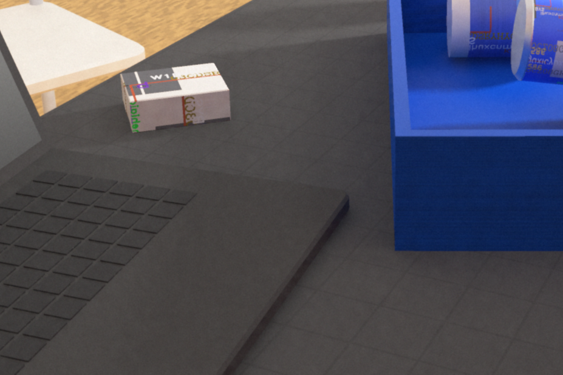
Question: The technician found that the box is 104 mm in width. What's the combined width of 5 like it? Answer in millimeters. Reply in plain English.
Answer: That comes to 520 mm.

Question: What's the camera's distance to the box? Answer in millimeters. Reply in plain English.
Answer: Seen from the camera, the box lies at a depth of 1061 mm.

